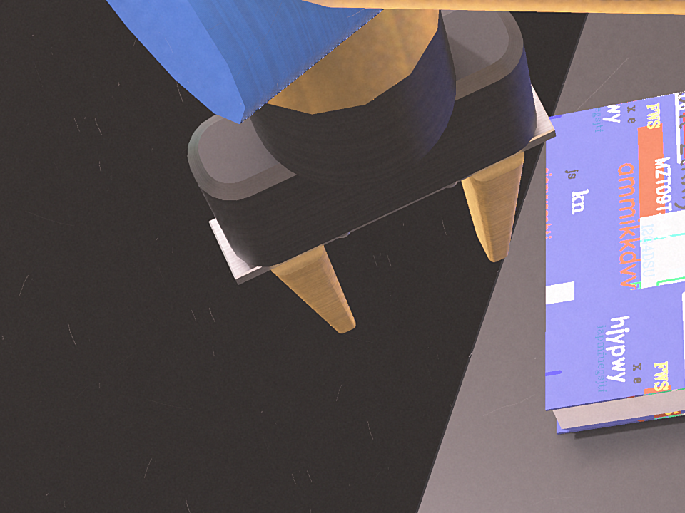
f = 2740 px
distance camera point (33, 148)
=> about 144.4 cm
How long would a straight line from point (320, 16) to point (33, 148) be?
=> about 86.9 cm
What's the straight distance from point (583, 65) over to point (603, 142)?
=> about 6.5 cm
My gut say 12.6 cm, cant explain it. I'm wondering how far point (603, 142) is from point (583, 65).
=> about 6.5 cm
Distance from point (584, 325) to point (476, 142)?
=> about 30.6 cm
